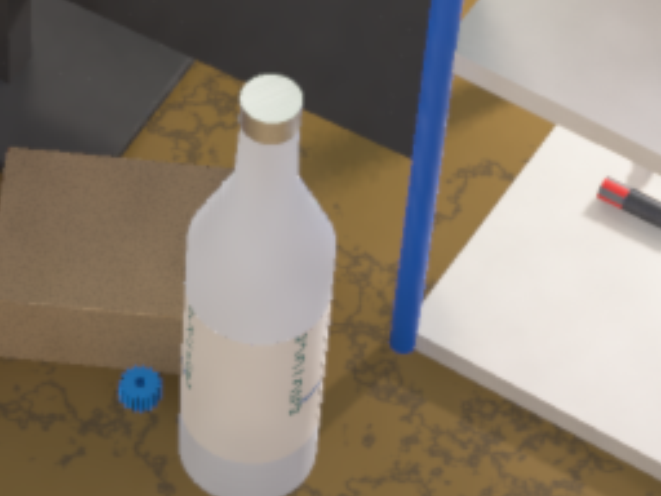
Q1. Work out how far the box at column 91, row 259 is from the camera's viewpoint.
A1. 181 cm

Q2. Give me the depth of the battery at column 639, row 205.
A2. 189 cm

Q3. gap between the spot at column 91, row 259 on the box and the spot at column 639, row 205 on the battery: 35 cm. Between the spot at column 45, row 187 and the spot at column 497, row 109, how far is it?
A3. 32 cm

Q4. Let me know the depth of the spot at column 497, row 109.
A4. 213 cm

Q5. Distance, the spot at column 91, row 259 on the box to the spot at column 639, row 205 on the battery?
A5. 35 cm

